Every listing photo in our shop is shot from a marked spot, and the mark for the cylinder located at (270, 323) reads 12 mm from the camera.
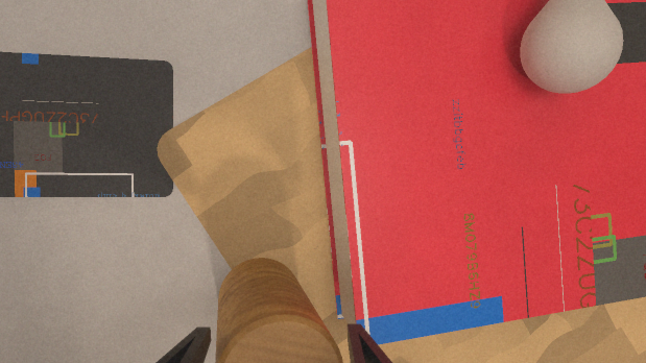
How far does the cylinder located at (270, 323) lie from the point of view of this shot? That 12 mm doesn't fit this picture. I'd estimate 12 centimeters.
